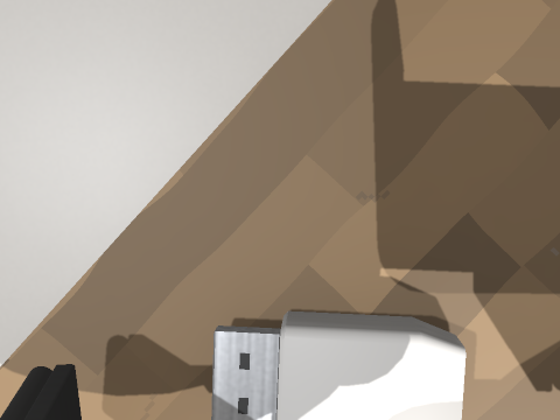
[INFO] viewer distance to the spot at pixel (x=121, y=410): 9.4 centimetres
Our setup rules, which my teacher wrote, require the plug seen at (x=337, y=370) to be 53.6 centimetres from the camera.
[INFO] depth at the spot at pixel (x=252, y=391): 8.5 centimetres
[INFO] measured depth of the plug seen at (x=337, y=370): 8.1 centimetres
